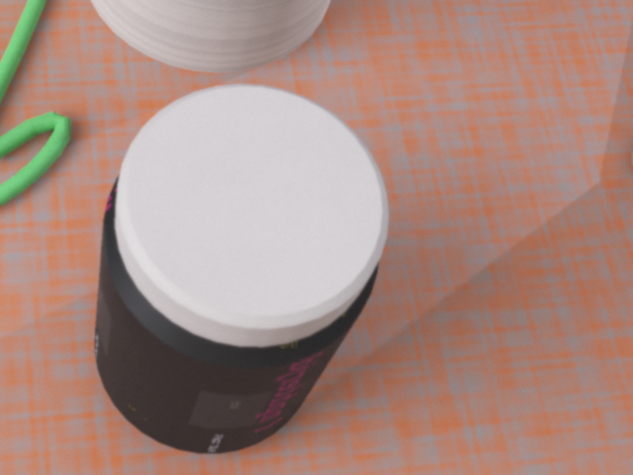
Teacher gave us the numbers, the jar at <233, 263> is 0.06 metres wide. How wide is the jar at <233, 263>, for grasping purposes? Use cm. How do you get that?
True size: about 6.0 cm (given)
There's nothing to calculate: the width is 6.0 cm.
